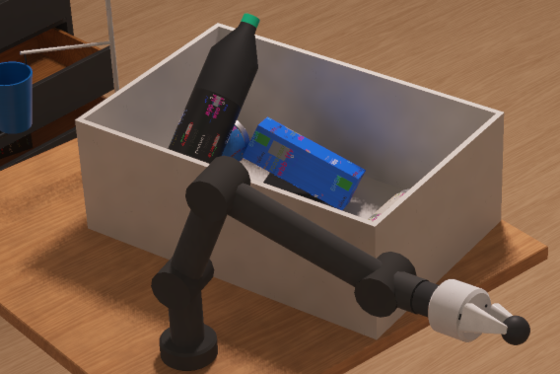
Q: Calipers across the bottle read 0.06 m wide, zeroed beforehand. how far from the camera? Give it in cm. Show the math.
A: Actual size = 6.0 cm (as stated)
Endpoints: (199, 77), (246, 97)
Size in pixels = sqrt((246 - 199)**2 + (97 - 77)**2) = 51 px
Focal length ~ 1950 px
Distance = focal length * actual size / size in pixels = 1950 * 6.0 / 51 = 229.4 cm
